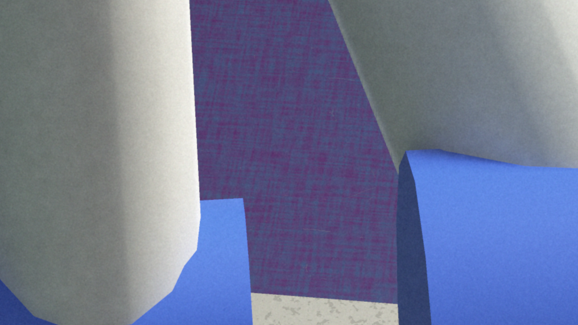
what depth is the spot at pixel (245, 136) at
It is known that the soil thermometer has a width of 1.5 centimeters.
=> Roughly 229.8 centimeters from the viewpoint.
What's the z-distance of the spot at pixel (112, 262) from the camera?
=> The camera is 85.4 centimeters from the spot at pixel (112, 262).
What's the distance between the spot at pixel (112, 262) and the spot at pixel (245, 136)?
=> Roughly 144.5 centimeters.
